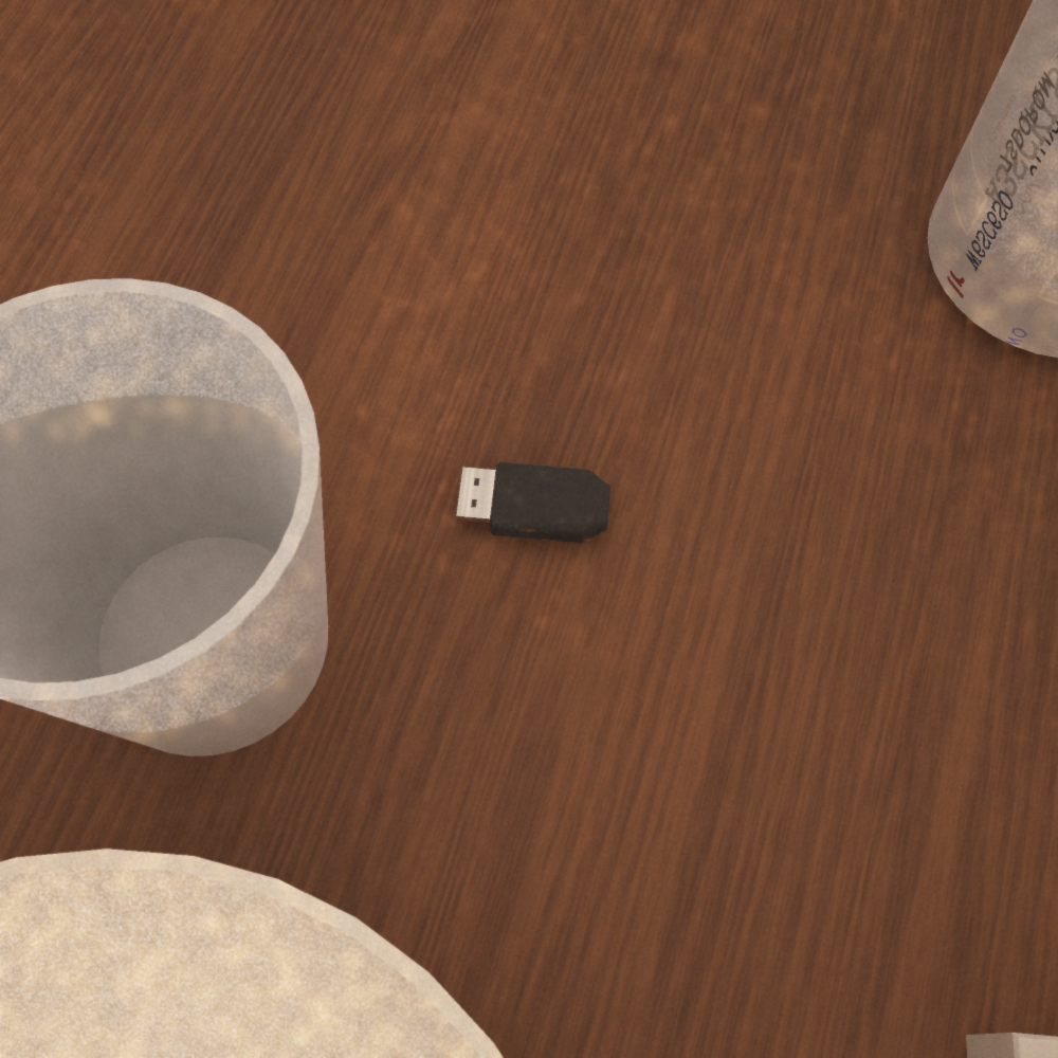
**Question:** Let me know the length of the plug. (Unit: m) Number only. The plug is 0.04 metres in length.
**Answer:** 0.04

